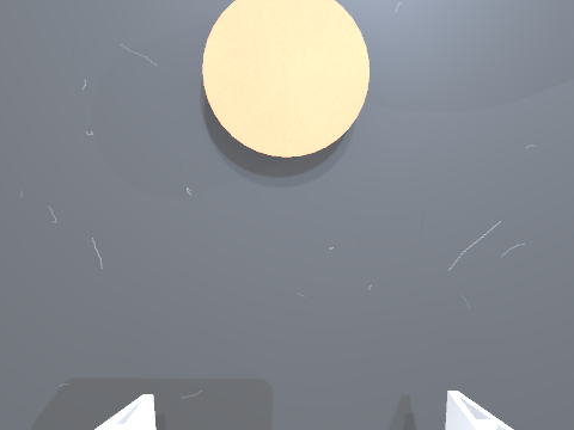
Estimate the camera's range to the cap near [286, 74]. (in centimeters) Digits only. 11.3
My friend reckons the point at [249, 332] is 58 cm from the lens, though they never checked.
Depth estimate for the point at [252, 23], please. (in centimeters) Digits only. 11.1
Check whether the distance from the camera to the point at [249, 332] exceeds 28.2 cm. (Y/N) N
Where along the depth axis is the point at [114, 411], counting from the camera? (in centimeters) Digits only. 14.3
